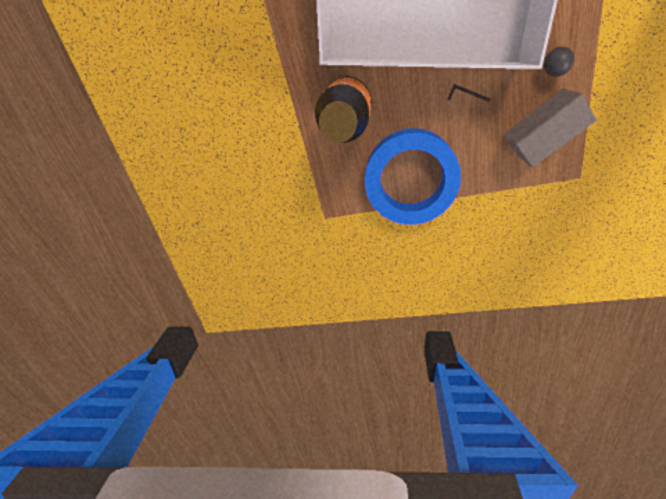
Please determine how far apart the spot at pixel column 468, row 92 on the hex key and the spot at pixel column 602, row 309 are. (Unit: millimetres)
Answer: 1543
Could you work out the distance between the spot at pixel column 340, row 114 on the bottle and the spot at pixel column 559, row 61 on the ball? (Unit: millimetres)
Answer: 230
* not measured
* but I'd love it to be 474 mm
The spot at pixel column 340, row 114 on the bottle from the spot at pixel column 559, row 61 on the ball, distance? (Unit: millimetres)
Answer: 230
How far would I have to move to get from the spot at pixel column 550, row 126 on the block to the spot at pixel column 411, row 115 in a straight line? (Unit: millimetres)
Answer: 144
